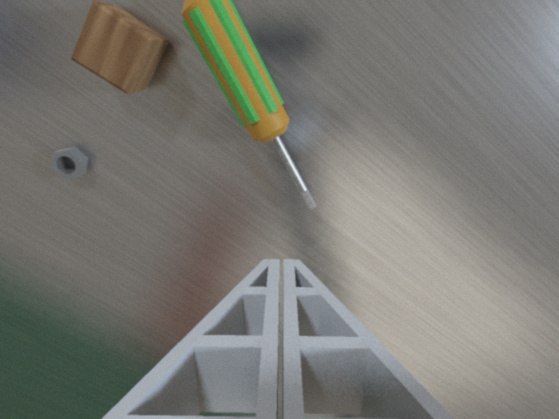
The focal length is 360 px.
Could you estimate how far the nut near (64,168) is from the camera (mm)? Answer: It's about 168 mm away.
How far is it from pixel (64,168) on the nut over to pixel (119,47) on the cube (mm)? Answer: About 69 mm.
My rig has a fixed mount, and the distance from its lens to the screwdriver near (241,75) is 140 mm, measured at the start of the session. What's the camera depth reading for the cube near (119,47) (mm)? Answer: It's 132 mm away.
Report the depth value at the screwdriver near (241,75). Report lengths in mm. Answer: No need to estimate: it's 140 mm.
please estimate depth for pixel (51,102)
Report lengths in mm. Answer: 163 mm.
